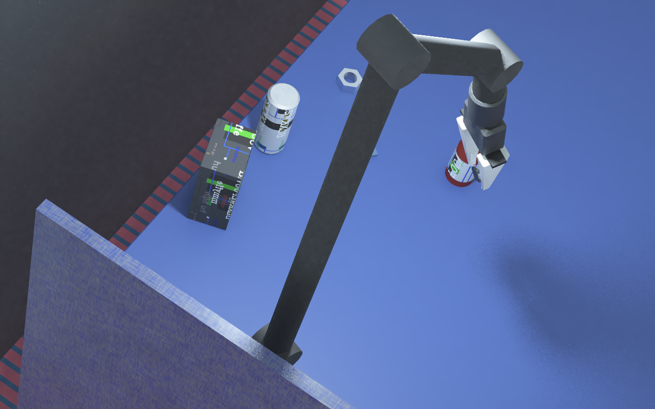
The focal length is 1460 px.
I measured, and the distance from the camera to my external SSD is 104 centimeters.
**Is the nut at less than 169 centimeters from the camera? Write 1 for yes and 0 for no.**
0

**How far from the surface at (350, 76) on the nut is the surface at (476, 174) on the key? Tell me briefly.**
Approximately 54 centimeters.

